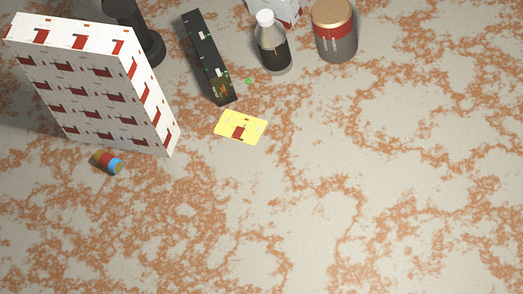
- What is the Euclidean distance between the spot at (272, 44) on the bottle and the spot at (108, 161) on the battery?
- approximately 35 centimeters
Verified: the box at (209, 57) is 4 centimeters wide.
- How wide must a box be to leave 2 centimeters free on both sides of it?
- 8 centimeters
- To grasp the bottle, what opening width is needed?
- approximately 6 centimeters
